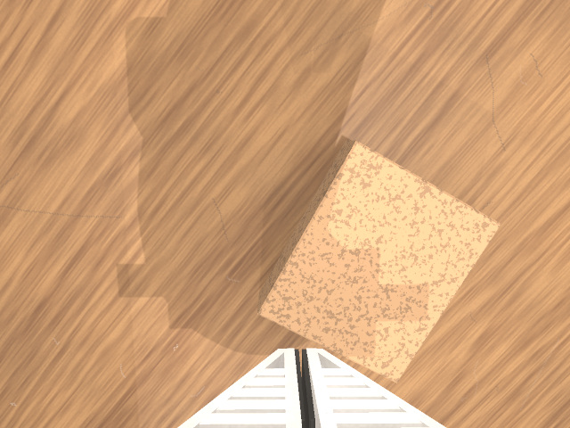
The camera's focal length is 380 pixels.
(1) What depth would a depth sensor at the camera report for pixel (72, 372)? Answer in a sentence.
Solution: In camera coordinates, pixel (72, 372) has a depth of 165 mm.
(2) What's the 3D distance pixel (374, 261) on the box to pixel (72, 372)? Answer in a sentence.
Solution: A straight line from pixel (374, 261) on the box to pixel (72, 372) would be 138 mm long.
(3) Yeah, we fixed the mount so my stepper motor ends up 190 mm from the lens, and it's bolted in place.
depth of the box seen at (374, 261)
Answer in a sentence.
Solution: Along the camera's viewing axis, the box seen at (374, 261) is 138 mm out.
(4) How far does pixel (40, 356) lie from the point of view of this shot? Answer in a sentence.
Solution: Along the camera's viewing axis, pixel (40, 356) is 163 mm out.
